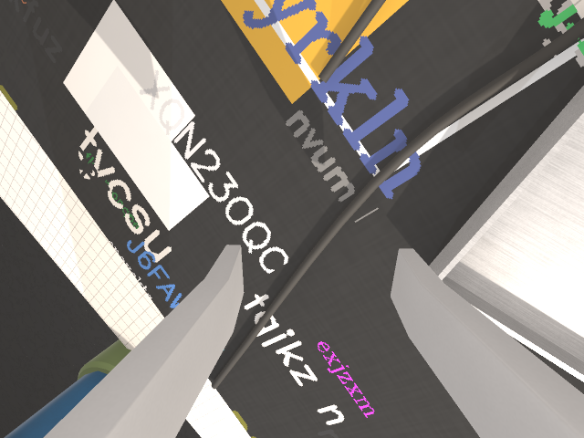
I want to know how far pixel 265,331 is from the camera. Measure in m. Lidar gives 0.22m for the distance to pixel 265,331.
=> 0.22m
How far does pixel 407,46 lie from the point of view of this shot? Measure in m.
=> around 0.143m
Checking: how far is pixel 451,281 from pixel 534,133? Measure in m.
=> around 0.08m
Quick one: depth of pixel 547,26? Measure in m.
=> around 0.125m
